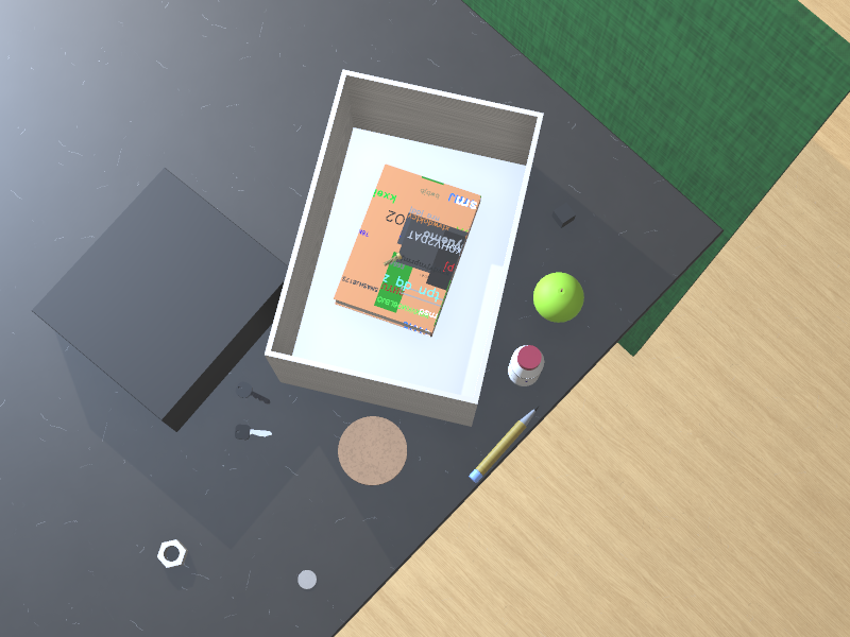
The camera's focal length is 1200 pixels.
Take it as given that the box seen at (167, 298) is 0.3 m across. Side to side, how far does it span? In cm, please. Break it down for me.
Real size = 30.0 cm (your figure)
So the width is 30.0 cm.
